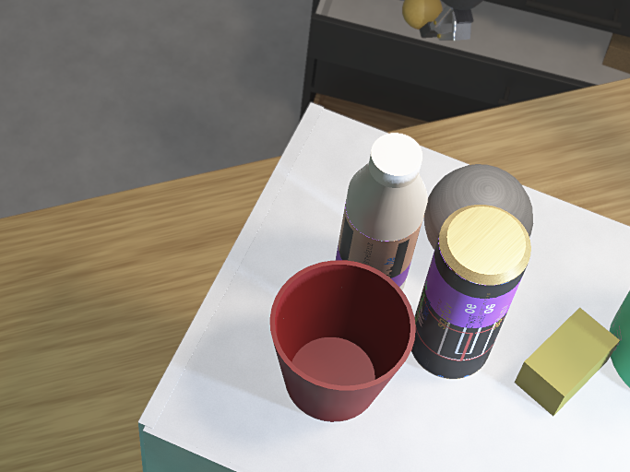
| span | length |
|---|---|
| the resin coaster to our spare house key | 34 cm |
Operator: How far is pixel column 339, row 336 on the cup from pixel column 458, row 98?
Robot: About 151.9 cm.
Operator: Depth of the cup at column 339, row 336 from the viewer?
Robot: About 86.9 cm.
